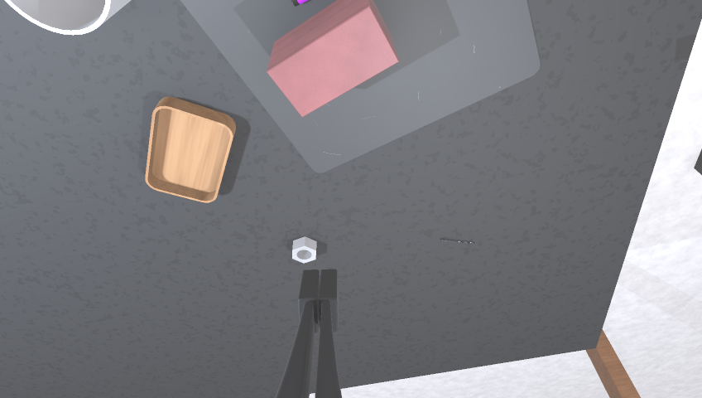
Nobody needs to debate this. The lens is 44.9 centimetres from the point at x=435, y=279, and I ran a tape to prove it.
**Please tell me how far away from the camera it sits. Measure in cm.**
44.9

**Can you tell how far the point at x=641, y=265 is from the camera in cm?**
142.2

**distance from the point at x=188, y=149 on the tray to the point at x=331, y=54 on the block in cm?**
15.6

